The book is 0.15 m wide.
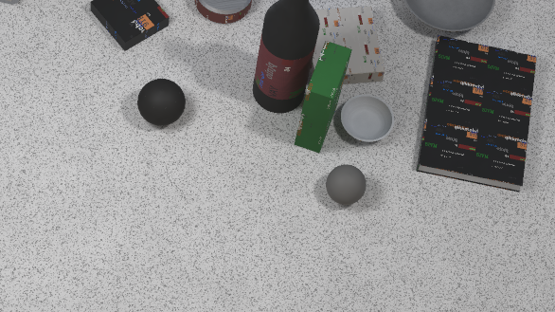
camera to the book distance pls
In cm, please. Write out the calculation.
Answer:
Actual span = 15.0 cm (given)
Endpoints: (426, 105), (528, 121)
Span in the image = sqrt((528 - 426)**2 + (121 - 105)**2) = 103 px
Focal length ~ 1510 px
Depth = focal length * actual span / span in the image = 1510 * 15.0 / 103 = 219.9 cm
